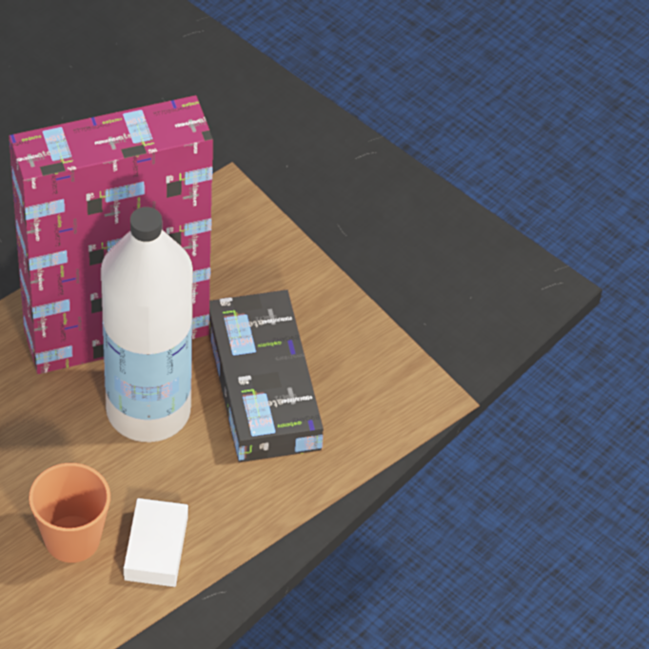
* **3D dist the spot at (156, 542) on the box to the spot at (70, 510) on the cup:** 0.1 m
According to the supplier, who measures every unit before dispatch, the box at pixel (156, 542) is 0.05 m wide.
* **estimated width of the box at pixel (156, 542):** 0.05 m
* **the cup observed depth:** 2.53 m
